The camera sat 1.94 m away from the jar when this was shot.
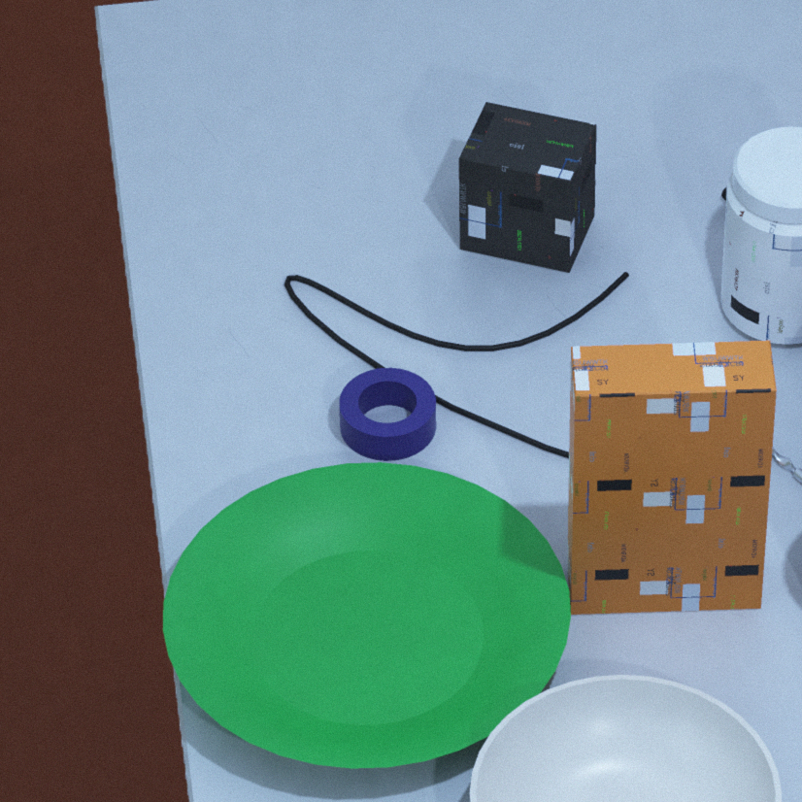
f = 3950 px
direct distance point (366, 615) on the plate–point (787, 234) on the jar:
0.28 m
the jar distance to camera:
1.94 m
